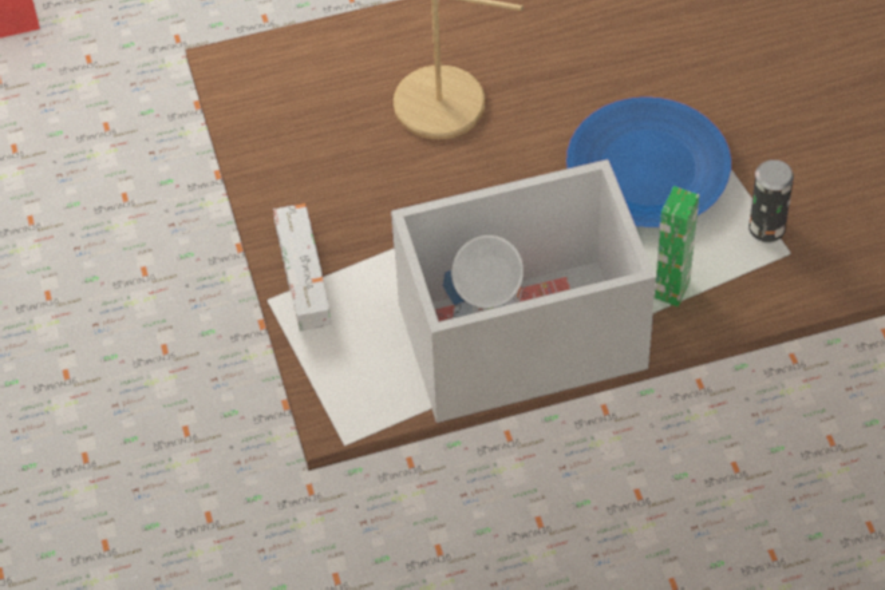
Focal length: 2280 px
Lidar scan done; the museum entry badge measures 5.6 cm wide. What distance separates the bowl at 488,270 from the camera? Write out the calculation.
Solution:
Real span ≈ 9.3 cm
Edge pixels: (453, 271), (522, 271)
Span in pixels = 522 - 453 = 69 px
Depth = focal length · real span / span in pixels = 2280 · 9.3 / 69 = 307.3 cm
